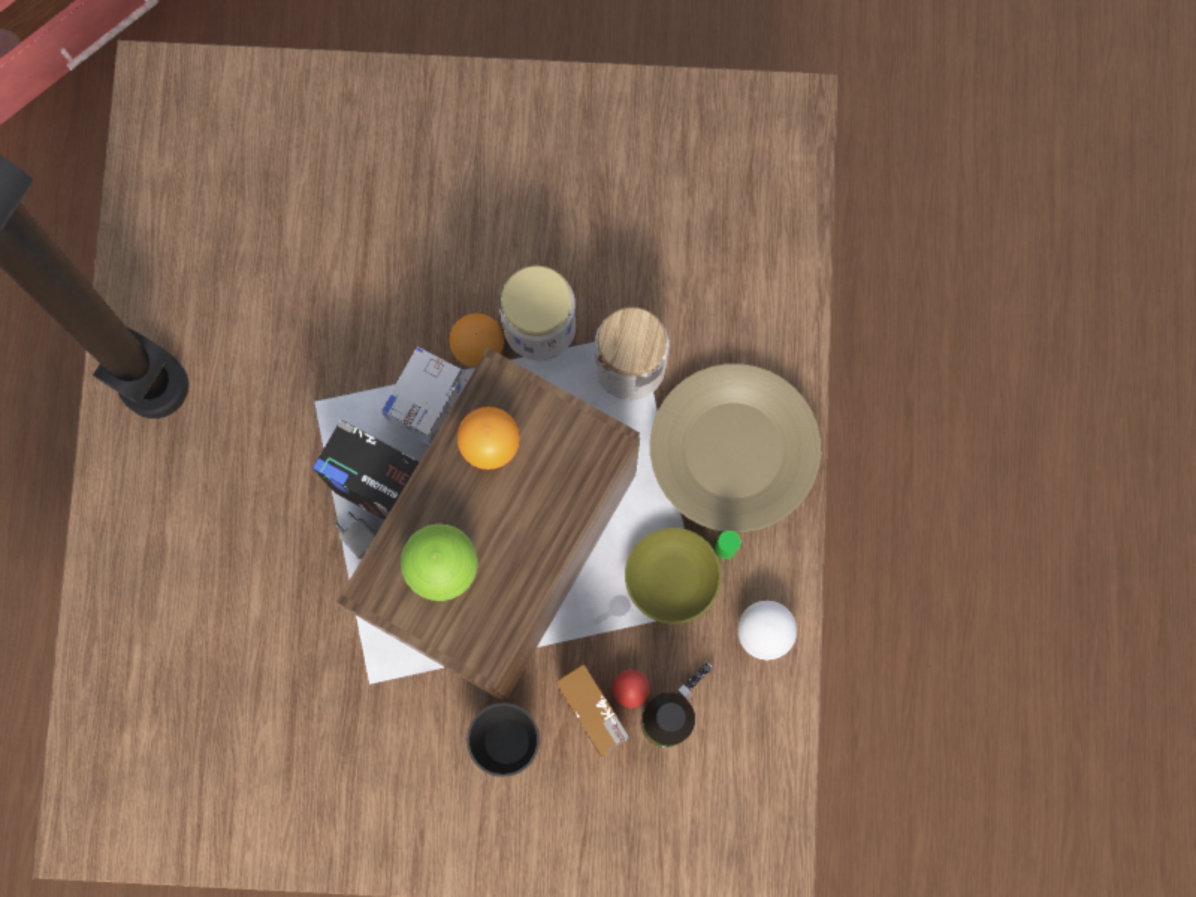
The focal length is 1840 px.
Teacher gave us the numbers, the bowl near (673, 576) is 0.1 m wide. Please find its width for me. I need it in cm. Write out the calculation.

Actual size = 10.0 cm, as given
No estimate is needed, so the answer is 10.0 cm.
